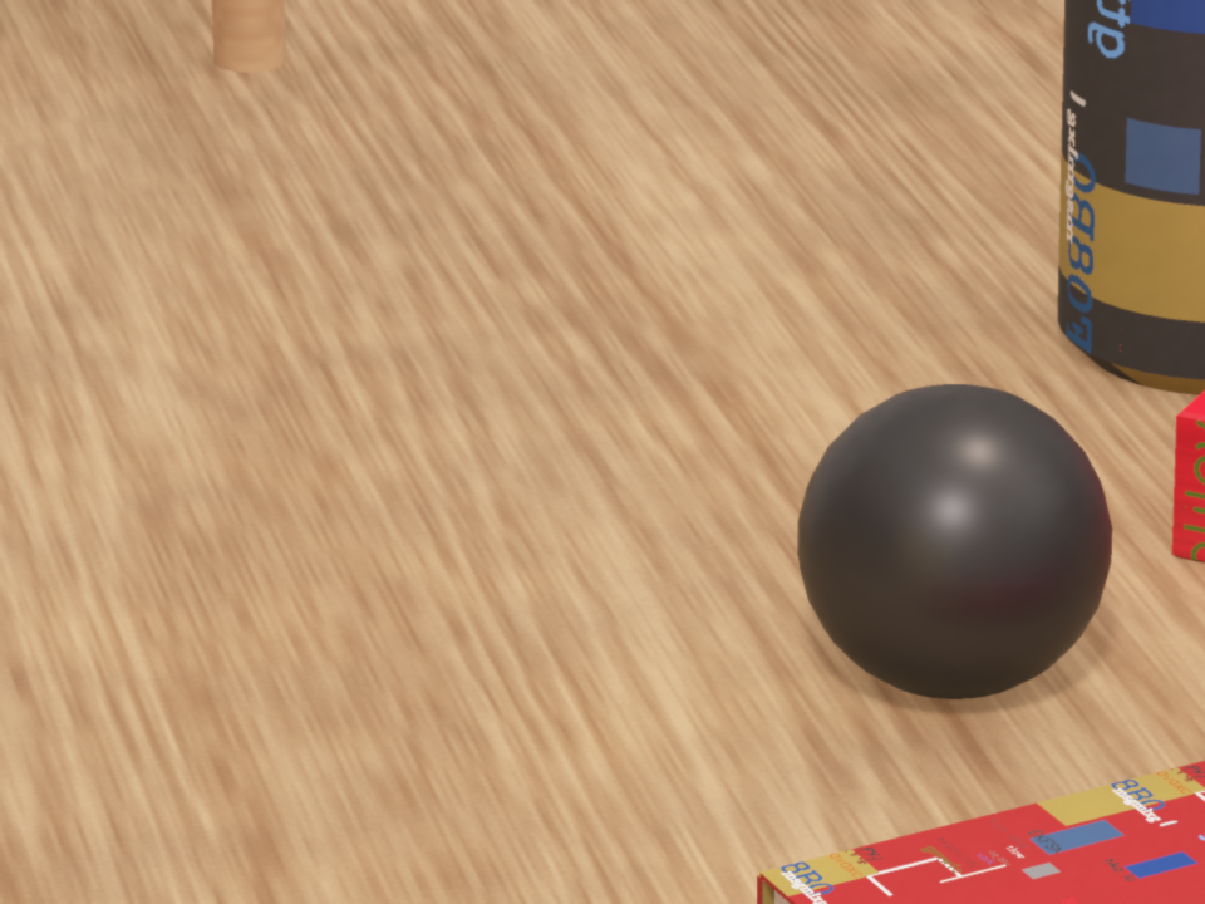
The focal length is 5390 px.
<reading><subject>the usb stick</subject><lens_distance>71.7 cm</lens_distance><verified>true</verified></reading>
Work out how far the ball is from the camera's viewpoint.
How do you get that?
True span ≈ 5.6 cm
Endpoints: (798, 541), (1111, 541)
Span in the image = 1111 − 798 = 313 px
Distance = focal length × true span / span in the image = 5390 × 5.6 / 313 = 96.4 cm
